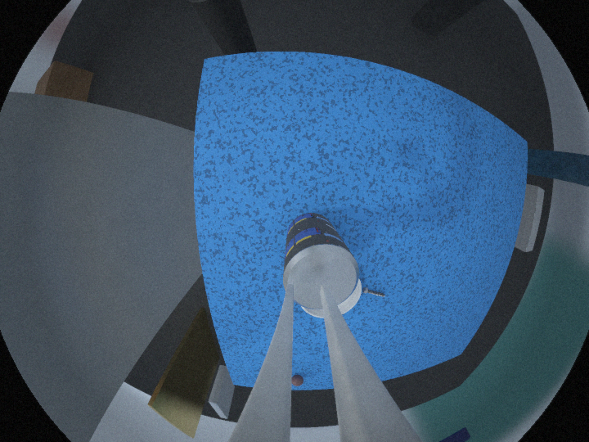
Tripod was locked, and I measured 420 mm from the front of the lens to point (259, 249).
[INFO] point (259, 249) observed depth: 420 mm
